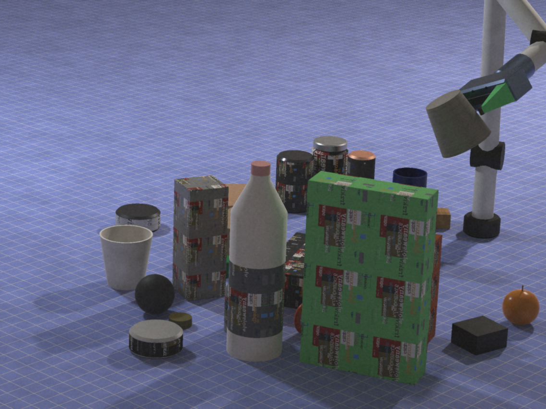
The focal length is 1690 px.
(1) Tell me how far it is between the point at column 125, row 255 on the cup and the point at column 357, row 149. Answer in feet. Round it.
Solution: approximately 3ft
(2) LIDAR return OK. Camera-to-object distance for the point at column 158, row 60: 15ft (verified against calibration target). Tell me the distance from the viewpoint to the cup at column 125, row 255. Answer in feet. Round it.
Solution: approximately 10ft
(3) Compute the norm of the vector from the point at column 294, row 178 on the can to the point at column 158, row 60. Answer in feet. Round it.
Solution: approximately 4ft
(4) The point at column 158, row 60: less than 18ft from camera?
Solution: yes
